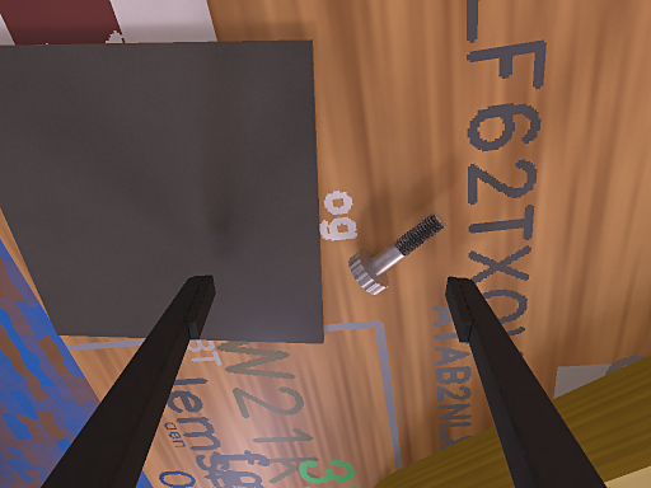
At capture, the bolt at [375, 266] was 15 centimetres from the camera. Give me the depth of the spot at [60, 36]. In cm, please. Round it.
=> 13
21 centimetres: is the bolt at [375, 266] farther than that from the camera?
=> no
